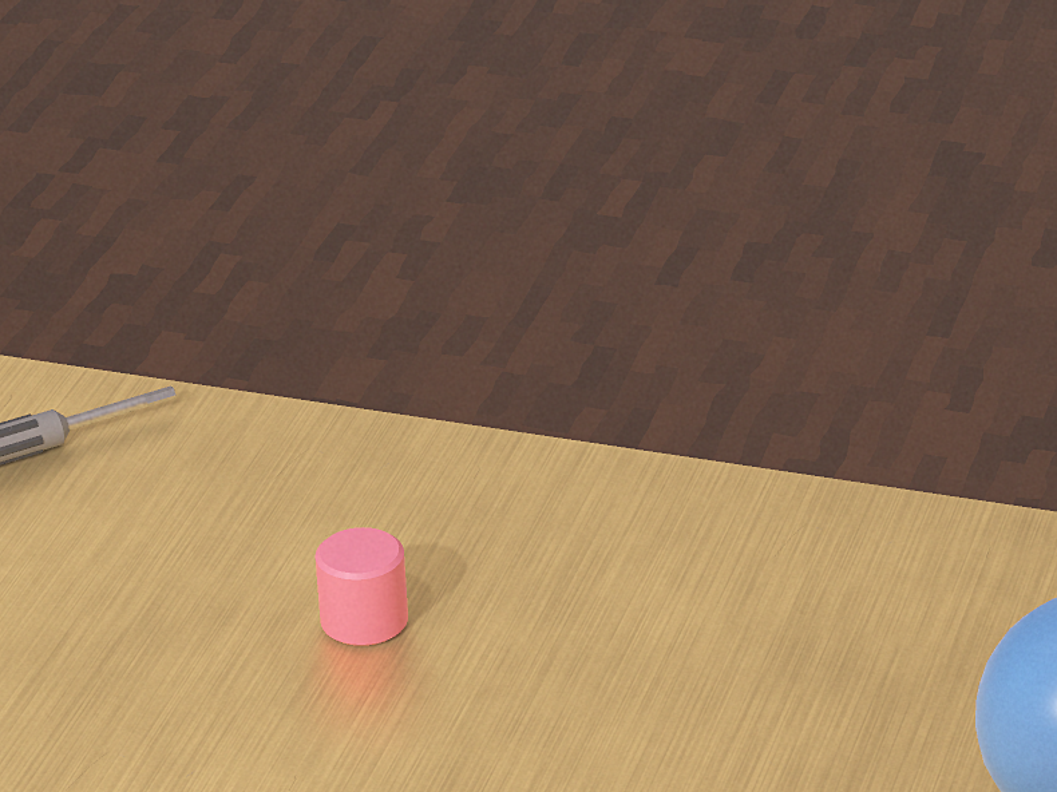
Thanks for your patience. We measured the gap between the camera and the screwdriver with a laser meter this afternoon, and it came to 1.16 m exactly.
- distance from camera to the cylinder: 1.06 m
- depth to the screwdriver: 1.16 m
